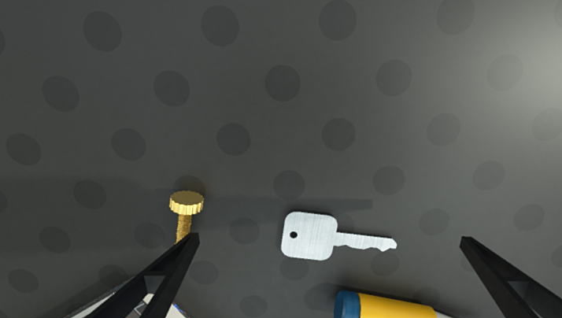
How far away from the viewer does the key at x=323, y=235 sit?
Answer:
Approximately 6.2 inches
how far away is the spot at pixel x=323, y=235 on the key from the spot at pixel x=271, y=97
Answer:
Approximately 2.8 inches
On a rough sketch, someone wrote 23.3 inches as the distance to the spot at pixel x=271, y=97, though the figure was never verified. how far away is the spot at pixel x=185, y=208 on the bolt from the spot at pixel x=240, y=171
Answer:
Approximately 1.1 inches
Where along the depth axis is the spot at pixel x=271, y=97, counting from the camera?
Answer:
Approximately 5.4 inches
